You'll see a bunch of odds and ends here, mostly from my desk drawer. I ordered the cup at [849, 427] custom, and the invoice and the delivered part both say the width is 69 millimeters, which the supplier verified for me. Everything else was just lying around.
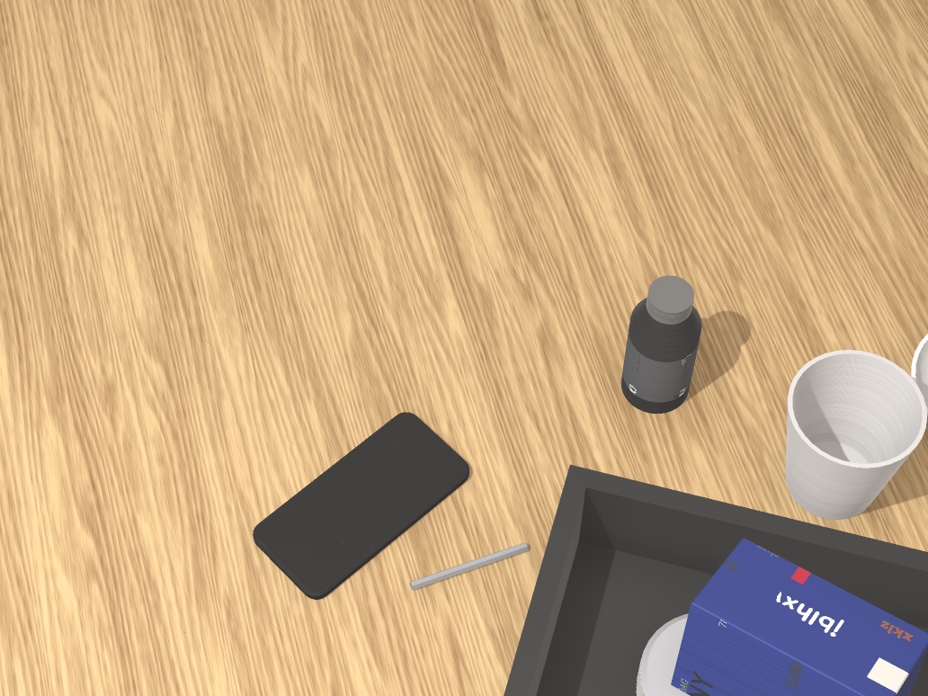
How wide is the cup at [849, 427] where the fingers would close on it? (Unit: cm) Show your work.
Real span = 6.9 cm, as given
No estimate is needed, so the answer is 6.9 cm.
